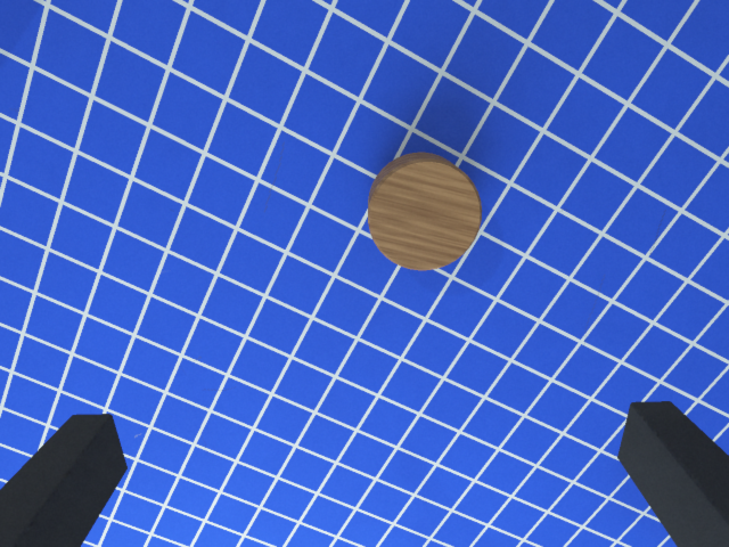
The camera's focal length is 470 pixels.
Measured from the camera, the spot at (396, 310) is 19.1 centimetres away.
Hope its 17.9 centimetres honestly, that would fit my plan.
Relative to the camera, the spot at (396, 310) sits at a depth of 19.1 centimetres.
